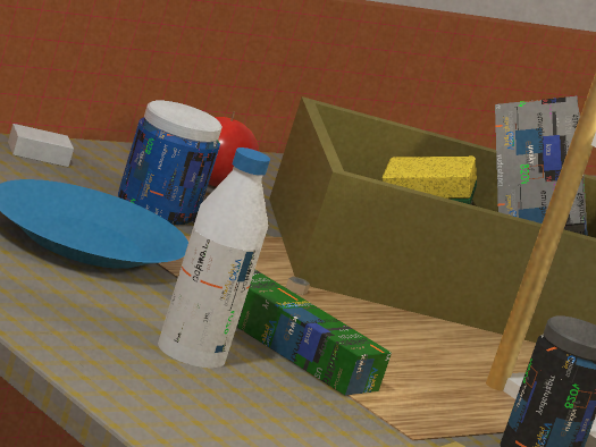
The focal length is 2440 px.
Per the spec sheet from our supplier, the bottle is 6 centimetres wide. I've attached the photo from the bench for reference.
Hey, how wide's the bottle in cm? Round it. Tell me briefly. 6 centimetres wide.
